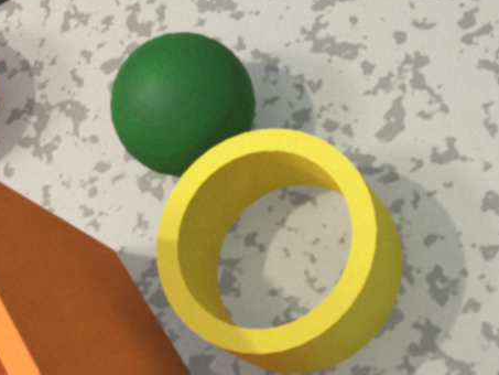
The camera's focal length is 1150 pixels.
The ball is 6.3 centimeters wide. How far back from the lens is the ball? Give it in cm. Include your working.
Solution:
Real size = 6.3 cm, as given
Edge pixels: (119, 138), (238, 59)
Apparent size = sqrt((238 - 119)^2 + (138 - 59)^2) = 143 px
Depth = focal length * real size / apparent size = 1150 * 6.3 / 143 = 50.7 cm
